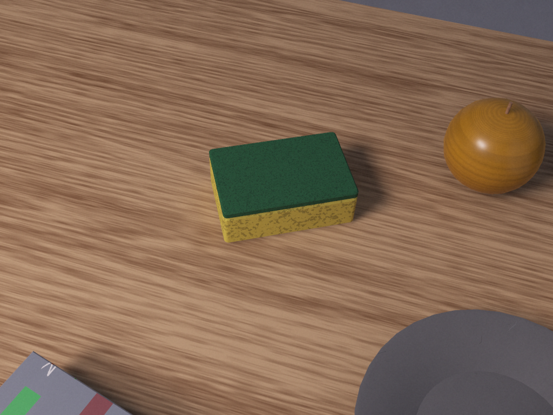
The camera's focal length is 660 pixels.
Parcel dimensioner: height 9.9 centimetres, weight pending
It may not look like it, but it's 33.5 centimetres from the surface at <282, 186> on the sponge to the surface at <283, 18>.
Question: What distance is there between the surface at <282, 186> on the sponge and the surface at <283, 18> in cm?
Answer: 33.5

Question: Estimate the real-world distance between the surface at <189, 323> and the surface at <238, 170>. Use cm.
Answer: 15.3

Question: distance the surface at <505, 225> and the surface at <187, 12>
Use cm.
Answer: 48.7

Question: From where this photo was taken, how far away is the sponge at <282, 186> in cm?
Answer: 62.2

